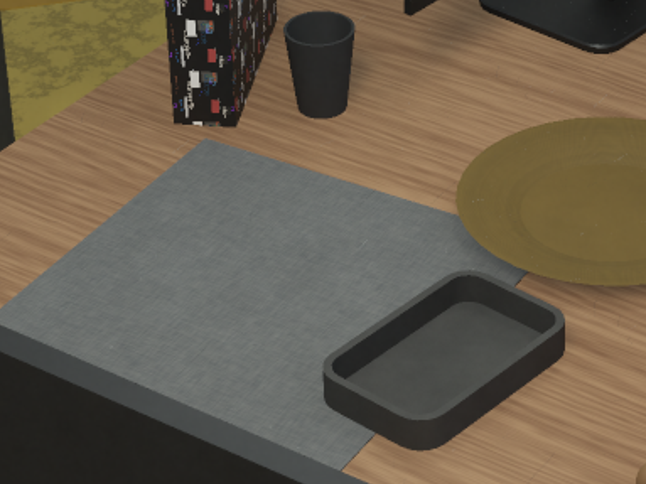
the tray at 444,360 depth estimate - 2.16 m.
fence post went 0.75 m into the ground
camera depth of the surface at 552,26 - 2.59 m.
